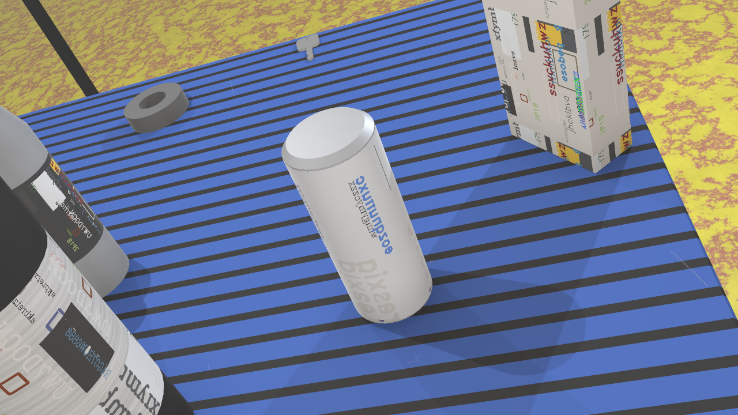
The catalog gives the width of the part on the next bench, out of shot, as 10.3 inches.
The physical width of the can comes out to 2 inches.
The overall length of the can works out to 5.4 inches.
